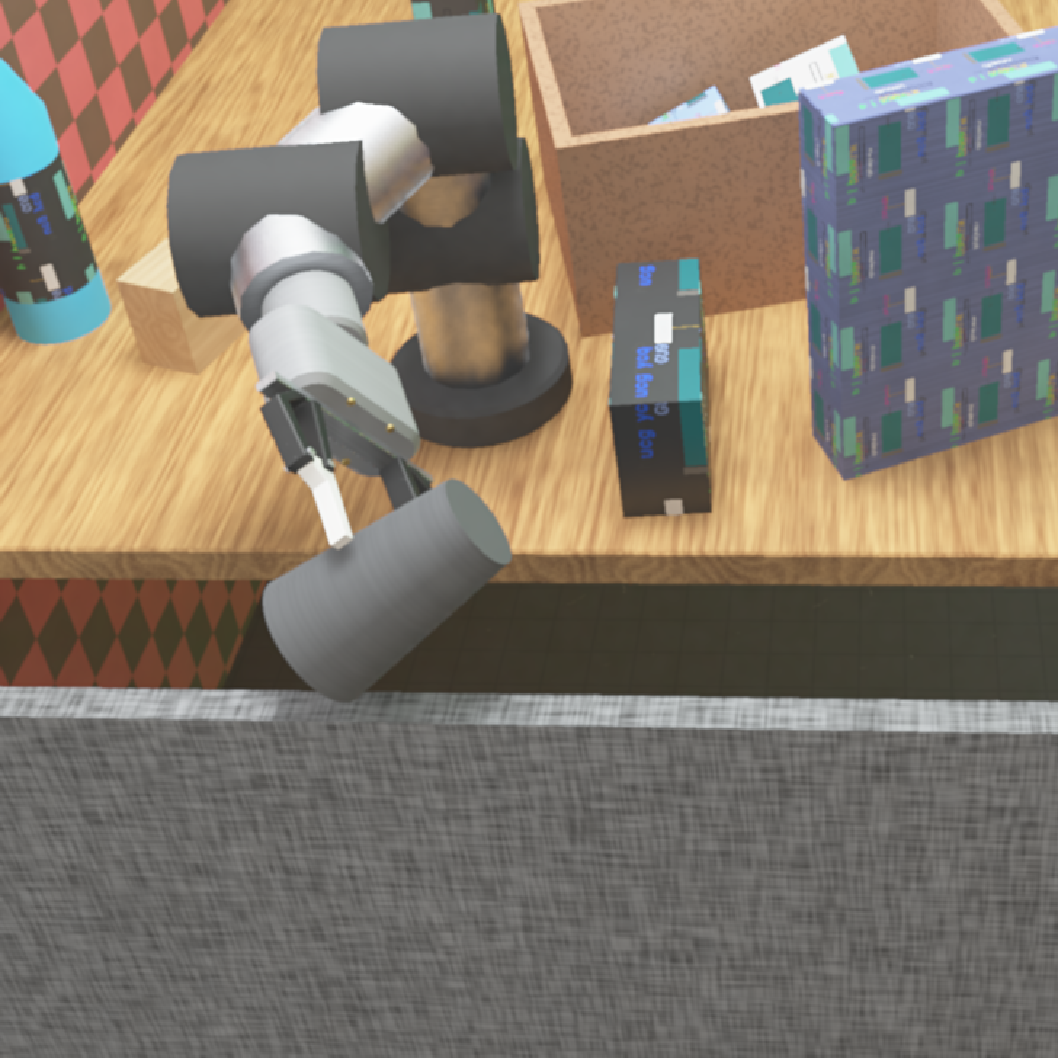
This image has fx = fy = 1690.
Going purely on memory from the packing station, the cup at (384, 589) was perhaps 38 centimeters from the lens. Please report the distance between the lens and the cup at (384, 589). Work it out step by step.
True span ~ 6.1 cm
Edges: (358, 533), (420, 639)
Span in pixels = sqrt((420 - 358)**2 + (639 - 533)**2) = 123 px
Depth = focal length * true span / span in pixels = 1690 * 6.1 / 123 = 83.8 cm
